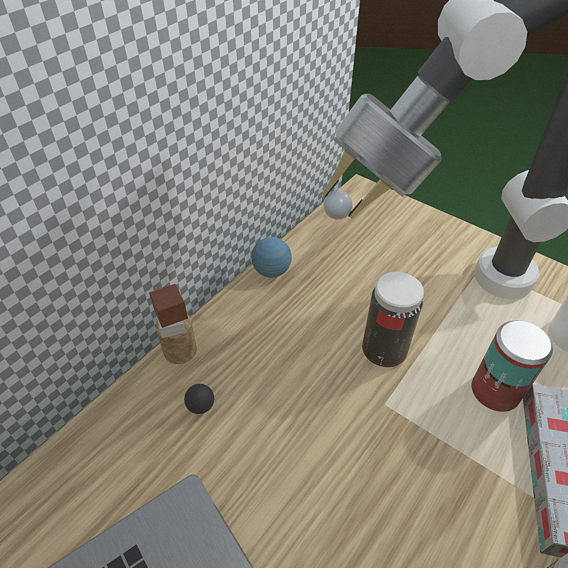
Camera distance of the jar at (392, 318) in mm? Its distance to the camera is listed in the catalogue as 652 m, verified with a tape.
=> Roughly 652 mm. The 652 m figure must have the wrong number or unit.
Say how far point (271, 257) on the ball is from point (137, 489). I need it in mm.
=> 380 mm
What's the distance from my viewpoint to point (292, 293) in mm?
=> 834 mm
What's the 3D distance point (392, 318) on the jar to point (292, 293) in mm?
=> 222 mm
